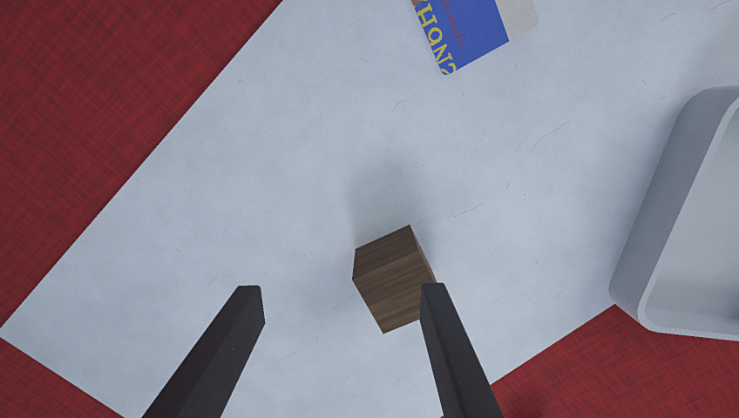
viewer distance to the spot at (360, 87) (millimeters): 173
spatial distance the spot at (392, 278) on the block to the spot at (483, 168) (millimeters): 84
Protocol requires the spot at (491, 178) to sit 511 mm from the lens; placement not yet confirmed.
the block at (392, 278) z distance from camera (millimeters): 165
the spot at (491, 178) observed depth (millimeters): 188
